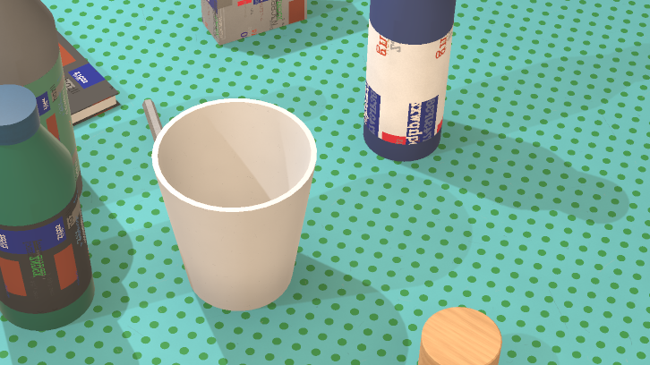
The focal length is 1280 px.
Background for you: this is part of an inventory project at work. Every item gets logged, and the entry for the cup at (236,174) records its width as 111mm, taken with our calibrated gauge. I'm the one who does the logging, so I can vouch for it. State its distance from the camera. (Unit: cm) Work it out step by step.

Real size = 11.1 cm (your figure)
Opposite edges: (171, 224), (312, 180)
Size in the image = sqrt((312 - 171)^2 + (224 - 180)^2) = 148 px
Distance from the camera = focal length * real size / size in the image = 1280 * 11.1 / 148 = 96.0 cm
